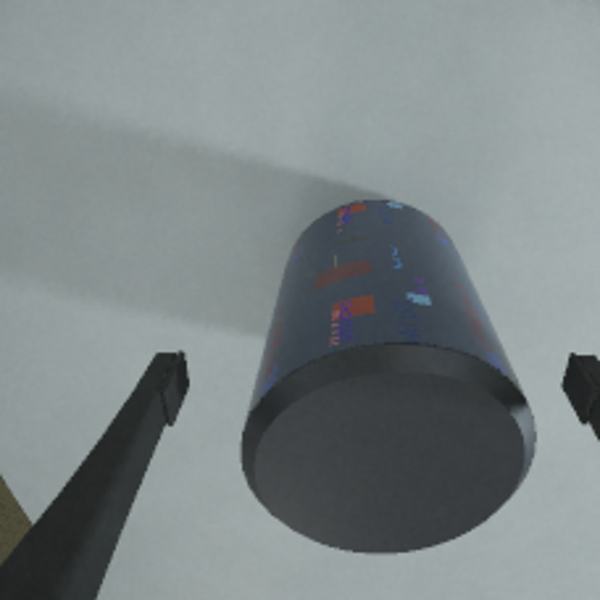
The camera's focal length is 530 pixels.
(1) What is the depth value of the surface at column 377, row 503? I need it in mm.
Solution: 128
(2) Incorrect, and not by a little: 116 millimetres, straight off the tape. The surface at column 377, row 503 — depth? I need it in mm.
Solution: 116
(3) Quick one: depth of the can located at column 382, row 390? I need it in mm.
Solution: 100
